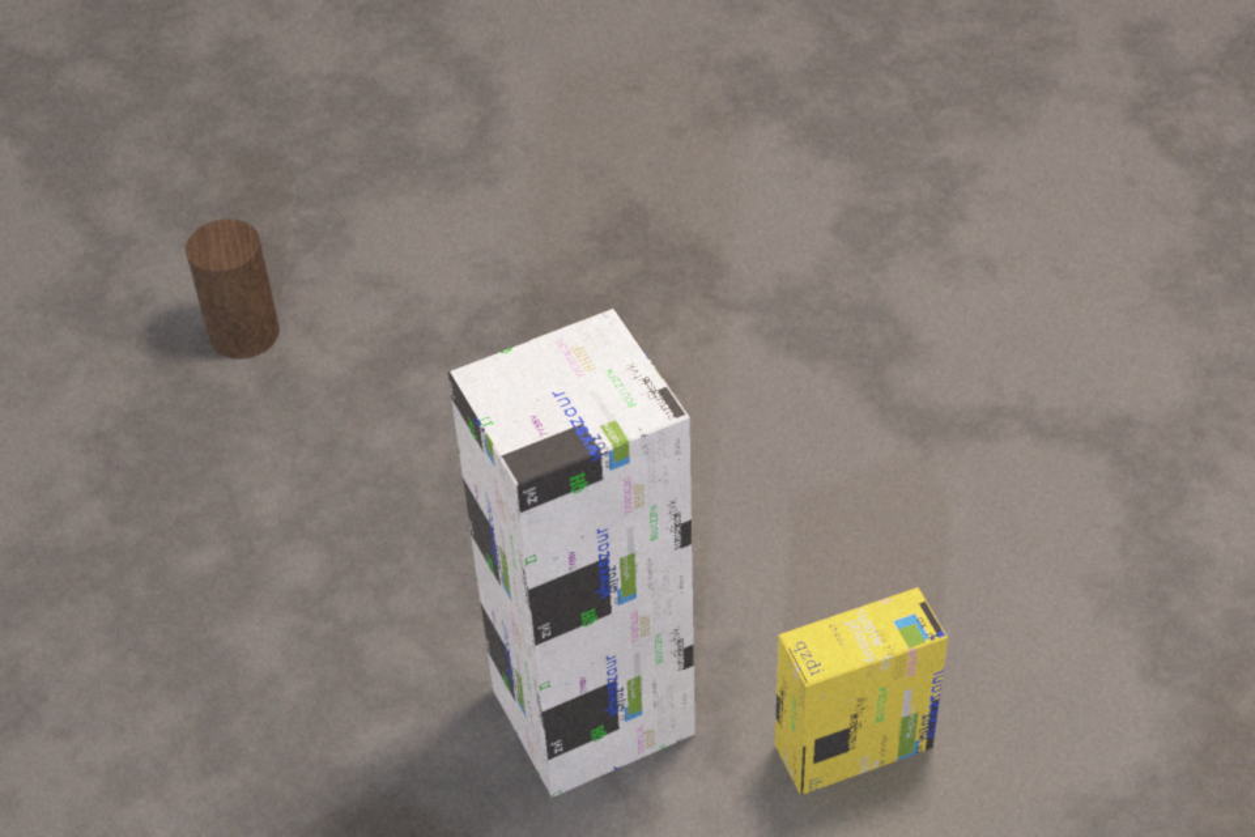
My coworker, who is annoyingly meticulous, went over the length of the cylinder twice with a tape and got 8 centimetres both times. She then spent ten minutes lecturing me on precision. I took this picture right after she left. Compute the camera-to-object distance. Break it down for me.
True span ~ 8.0 cm (from the question)
Edges: (216, 221), (250, 357)
Apparent span = sqrt((250 - 216)**2 + (357 - 221)**2) = 140 px
Focal length ~ 2160 px
Distance from the camera = focal length * true span / apparent span = 2160 * 8.0 / 140 = 123.4 cm
